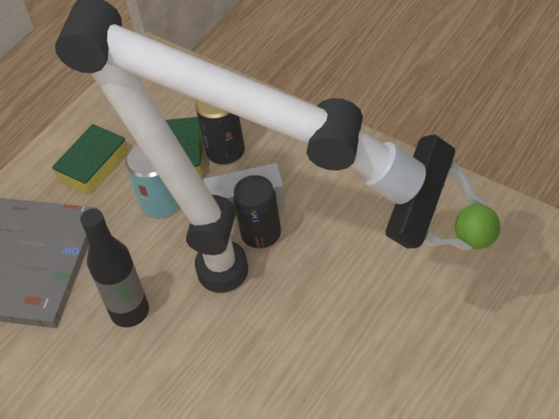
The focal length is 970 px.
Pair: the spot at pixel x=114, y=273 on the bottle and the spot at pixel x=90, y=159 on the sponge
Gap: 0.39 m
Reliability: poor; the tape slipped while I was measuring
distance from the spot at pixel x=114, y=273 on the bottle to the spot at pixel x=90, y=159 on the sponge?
0.33 m

